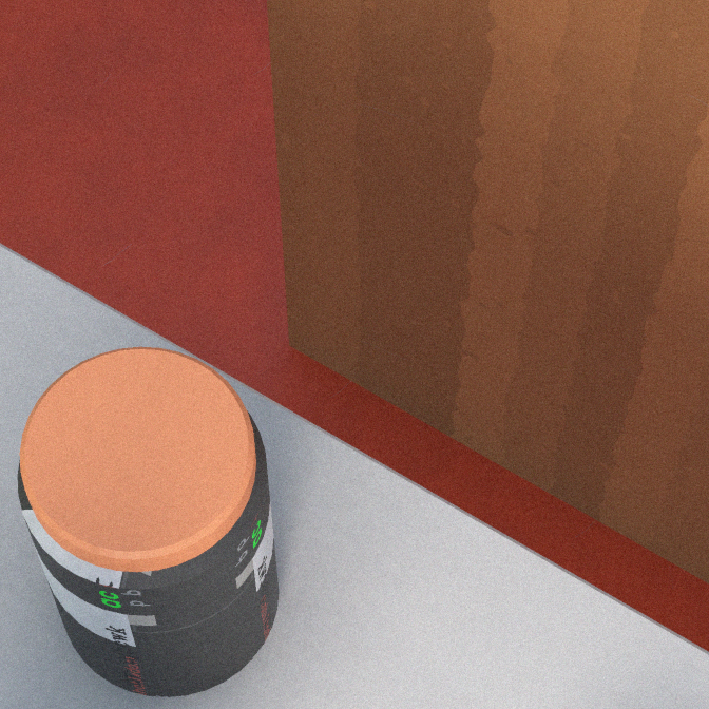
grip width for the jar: 8.4 centimeters
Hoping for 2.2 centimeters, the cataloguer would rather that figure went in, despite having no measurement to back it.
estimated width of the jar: 8.4 centimeters
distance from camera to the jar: 69.1 centimeters
